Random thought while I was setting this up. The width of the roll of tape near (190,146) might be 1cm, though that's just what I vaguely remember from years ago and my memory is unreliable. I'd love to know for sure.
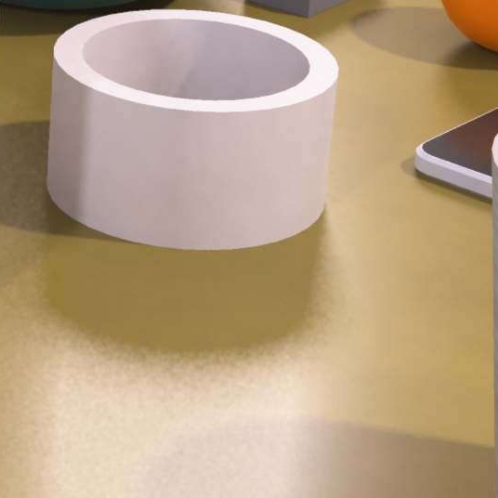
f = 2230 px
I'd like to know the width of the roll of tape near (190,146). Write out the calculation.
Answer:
Distance from the camera ≈ 73.2 cm
Edge pixels: (50, 115), (330, 143)
Size in pixels = √((330 - 50)² + (143 - 115)²) = 281 px
Physical size = distance from the camera × size in pixels / focal length = 73.2 × 281 / 2230 = 9.2 cm
